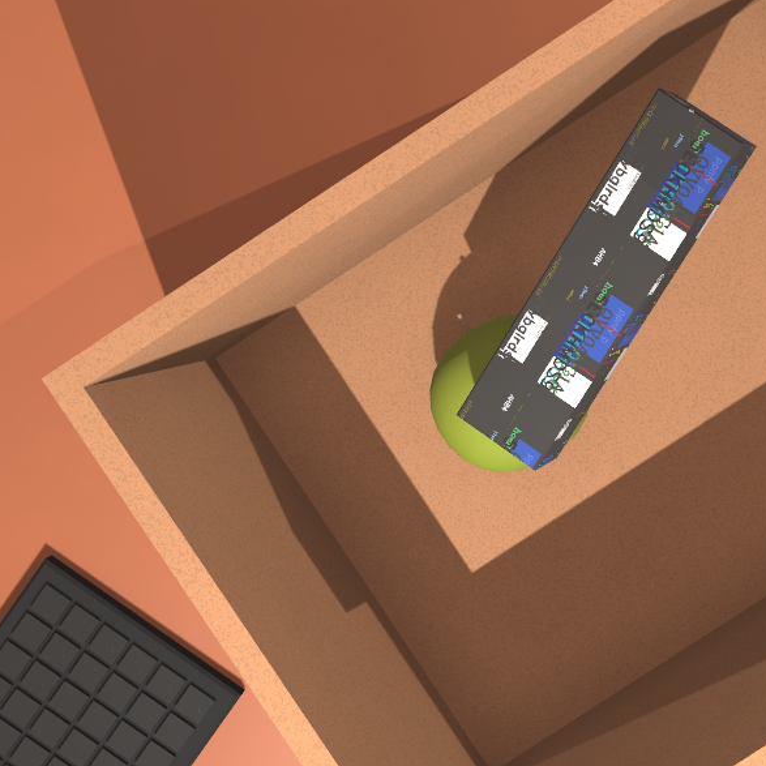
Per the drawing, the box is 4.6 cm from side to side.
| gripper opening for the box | 4.6 cm |
